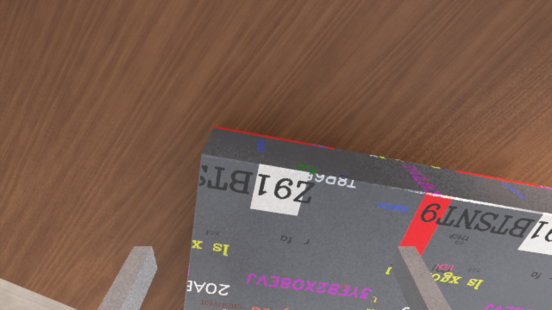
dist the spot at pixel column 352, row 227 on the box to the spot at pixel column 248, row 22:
12.5 cm.
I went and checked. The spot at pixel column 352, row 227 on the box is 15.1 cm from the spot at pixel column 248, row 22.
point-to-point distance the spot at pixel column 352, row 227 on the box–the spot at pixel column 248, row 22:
15.1 cm.
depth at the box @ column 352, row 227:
20.6 cm.
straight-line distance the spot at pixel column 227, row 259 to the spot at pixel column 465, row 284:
18.4 cm.
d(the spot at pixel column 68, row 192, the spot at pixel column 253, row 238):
15.8 cm.
